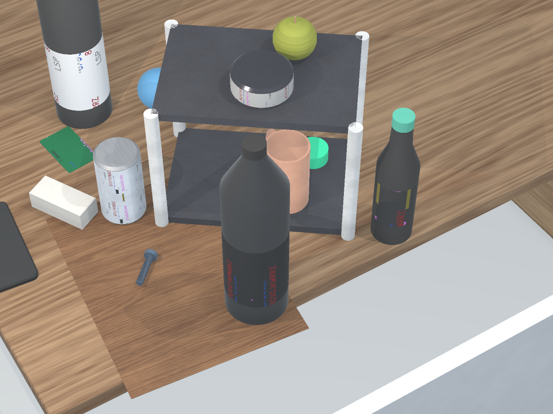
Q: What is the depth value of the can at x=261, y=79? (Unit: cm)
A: 163 cm.
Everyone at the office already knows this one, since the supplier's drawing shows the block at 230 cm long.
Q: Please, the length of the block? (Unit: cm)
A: About 10 cm, going by the photo. Is 230 cm a typo?
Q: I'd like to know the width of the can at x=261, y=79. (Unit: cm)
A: 8 cm.
